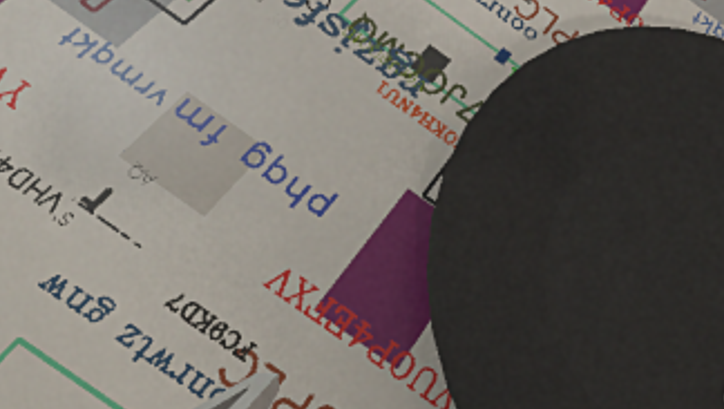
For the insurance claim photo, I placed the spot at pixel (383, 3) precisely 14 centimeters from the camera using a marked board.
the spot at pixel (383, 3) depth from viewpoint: 14 centimeters
